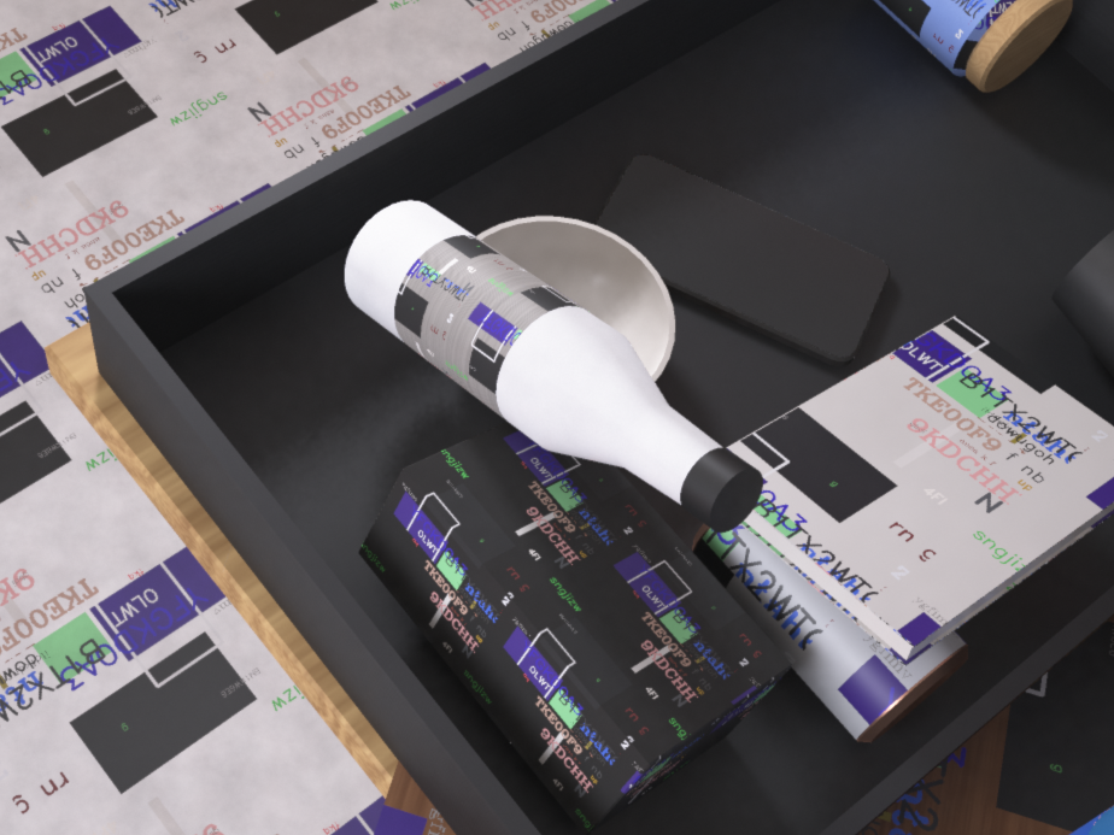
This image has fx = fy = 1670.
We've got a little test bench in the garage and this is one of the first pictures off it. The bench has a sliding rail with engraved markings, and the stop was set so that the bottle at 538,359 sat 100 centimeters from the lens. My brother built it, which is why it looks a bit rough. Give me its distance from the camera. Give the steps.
Depth ≈ 100.0 cm (given)
Answer: 100.0 cm
